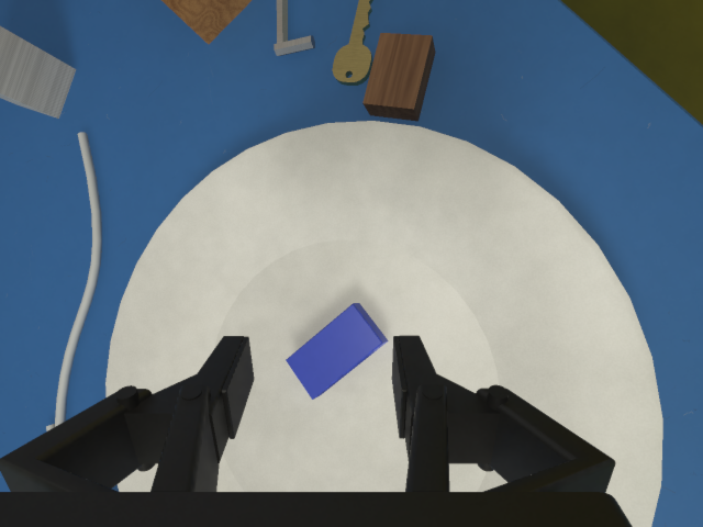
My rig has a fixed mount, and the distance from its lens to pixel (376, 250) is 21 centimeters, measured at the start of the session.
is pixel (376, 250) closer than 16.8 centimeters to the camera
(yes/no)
no

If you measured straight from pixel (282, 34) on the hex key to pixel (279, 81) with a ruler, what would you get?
Measured point to point, pixel (282, 34) on the hex key and pixel (279, 81) are 2.5 centimeters apart.

